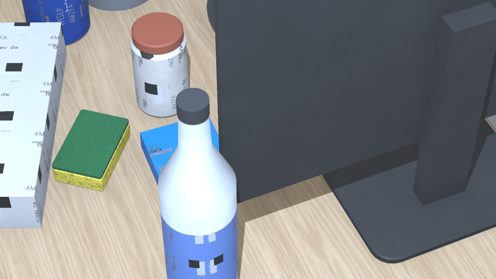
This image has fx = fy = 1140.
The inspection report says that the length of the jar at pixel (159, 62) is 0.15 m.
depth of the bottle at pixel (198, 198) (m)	1.235
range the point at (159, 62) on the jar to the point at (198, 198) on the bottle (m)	0.354
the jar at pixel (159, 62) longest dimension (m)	0.15
